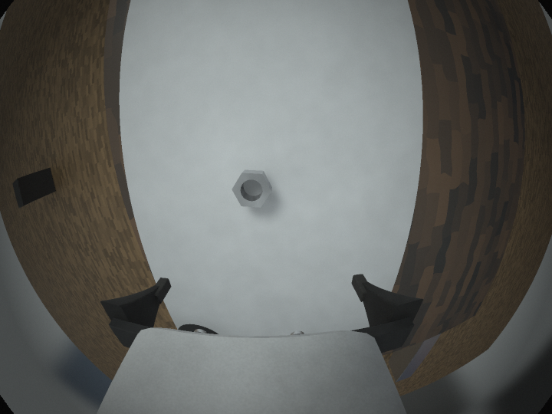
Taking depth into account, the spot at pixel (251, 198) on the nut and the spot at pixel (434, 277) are 31 cm apart.
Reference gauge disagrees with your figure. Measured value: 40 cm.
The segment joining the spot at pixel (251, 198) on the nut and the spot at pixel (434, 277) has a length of 40 cm.
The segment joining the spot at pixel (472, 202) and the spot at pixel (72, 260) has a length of 323 cm.
